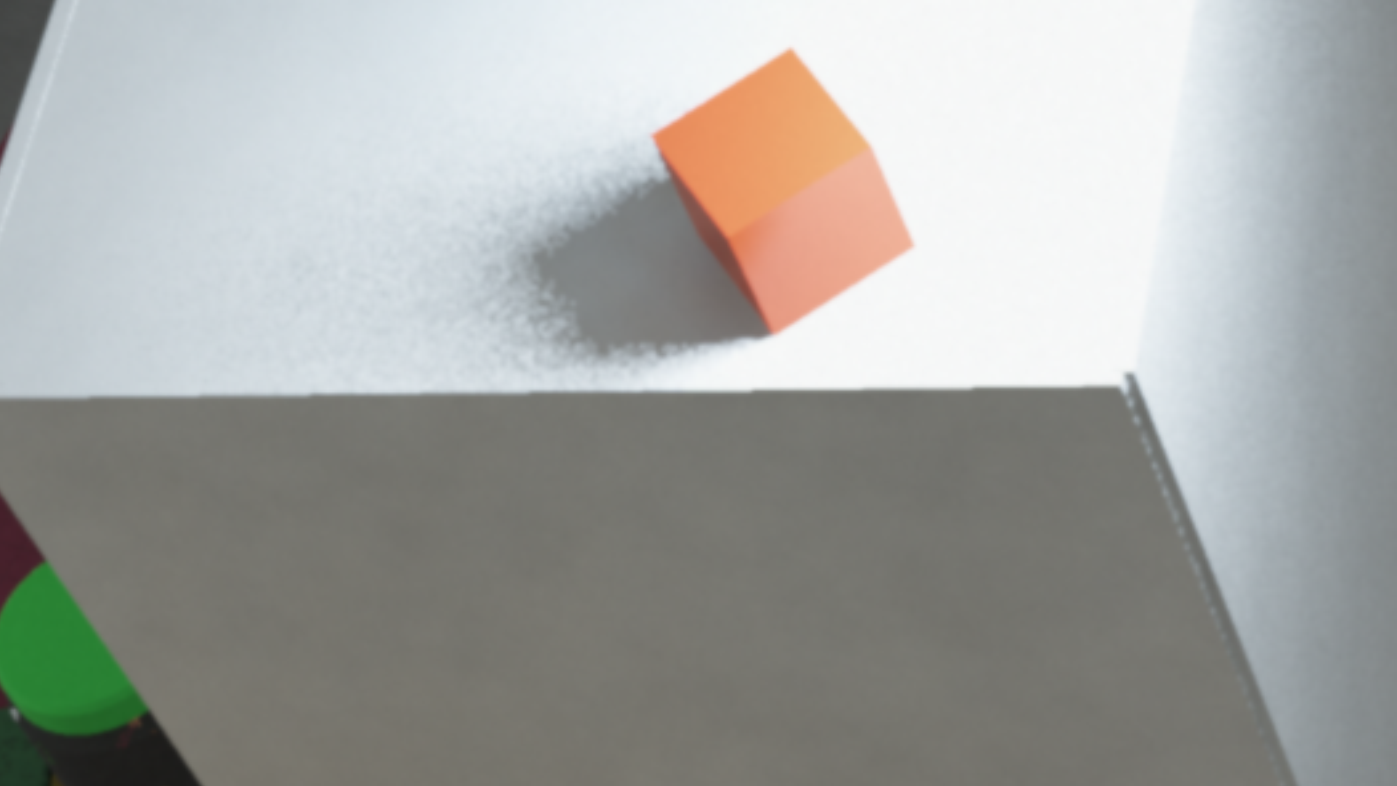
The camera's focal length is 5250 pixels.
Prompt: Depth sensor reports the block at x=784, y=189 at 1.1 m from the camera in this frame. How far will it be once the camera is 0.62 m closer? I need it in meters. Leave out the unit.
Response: 0.48

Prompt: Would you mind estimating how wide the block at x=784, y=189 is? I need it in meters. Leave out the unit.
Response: 0.04

